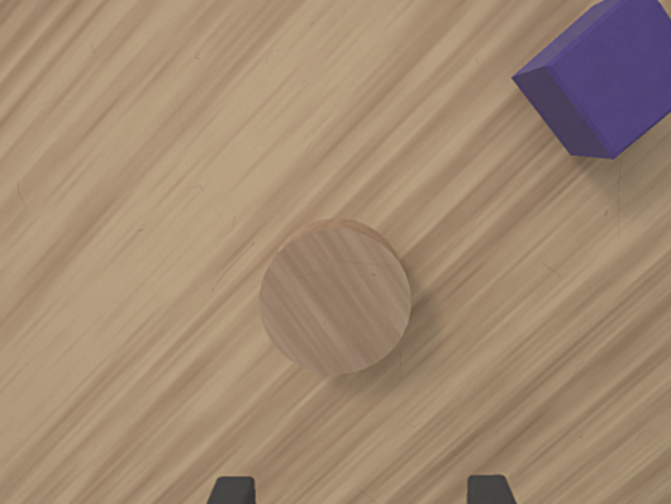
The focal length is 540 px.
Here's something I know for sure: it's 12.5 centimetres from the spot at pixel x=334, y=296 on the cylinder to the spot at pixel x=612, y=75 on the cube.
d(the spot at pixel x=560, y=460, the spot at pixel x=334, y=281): 14.7 centimetres
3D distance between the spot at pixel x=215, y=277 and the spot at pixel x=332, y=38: 11.1 centimetres
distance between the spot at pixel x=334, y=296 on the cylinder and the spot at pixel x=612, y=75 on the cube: 12.5 centimetres
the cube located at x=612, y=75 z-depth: 17.8 centimetres
